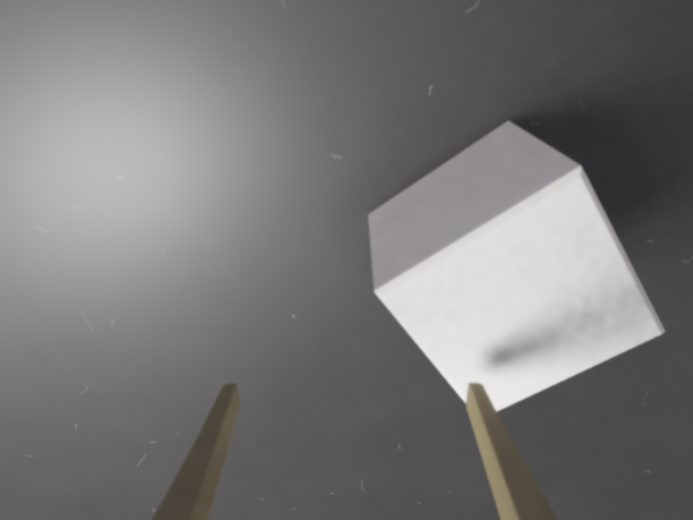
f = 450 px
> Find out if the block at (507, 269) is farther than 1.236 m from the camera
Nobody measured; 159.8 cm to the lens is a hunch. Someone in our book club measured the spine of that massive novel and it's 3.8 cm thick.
No.
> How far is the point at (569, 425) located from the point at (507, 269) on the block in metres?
0.137 m.
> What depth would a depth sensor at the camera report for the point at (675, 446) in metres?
0.21 m.
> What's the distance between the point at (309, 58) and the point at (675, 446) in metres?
0.233 m.
